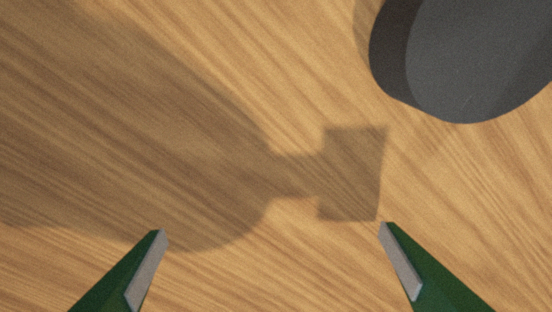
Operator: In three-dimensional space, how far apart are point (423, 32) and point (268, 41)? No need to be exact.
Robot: 5 centimetres
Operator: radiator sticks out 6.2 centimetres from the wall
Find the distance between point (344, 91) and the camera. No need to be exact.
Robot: 10 centimetres
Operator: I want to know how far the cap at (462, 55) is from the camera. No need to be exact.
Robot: 7 centimetres
